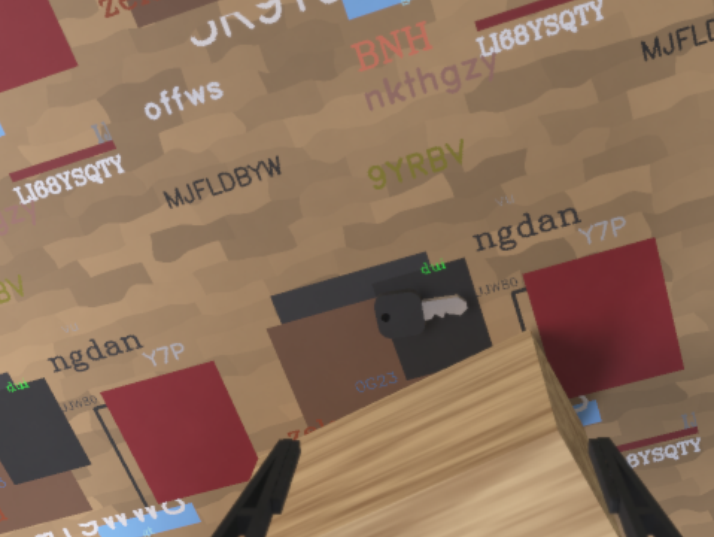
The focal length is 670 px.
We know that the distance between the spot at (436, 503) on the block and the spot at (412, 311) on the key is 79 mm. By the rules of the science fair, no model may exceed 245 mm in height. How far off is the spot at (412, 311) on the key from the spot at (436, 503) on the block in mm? That's given as 79 mm.
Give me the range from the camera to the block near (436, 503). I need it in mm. It's 227 mm away.
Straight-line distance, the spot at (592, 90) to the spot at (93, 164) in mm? It comes to 197 mm.
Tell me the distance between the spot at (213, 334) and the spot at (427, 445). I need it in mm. 106 mm
